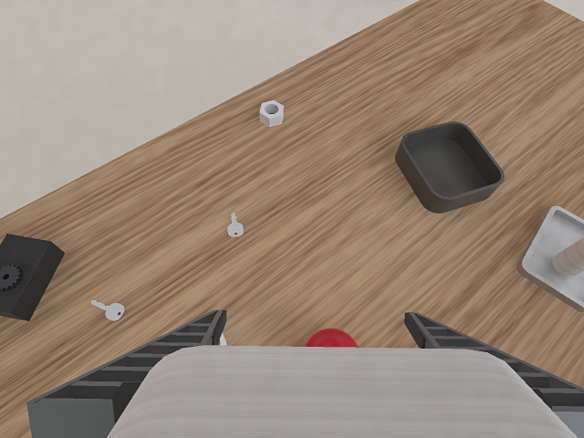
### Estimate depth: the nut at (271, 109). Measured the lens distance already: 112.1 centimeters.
112.1 centimeters.

